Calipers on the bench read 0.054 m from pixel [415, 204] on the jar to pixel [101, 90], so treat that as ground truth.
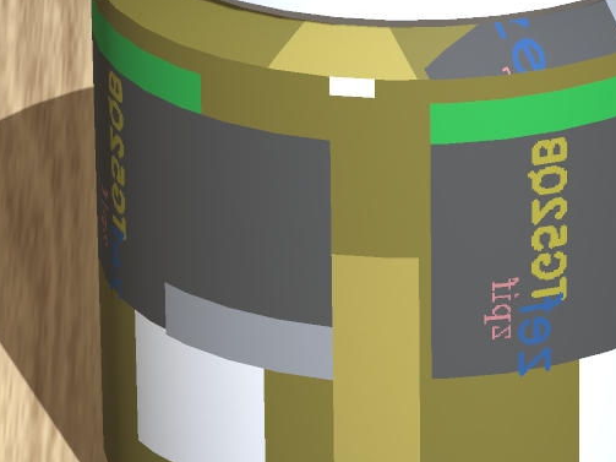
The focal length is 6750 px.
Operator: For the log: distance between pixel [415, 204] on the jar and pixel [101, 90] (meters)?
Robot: 0.054
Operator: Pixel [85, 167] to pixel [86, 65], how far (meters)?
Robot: 0.041
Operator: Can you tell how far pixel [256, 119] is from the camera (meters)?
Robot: 0.896
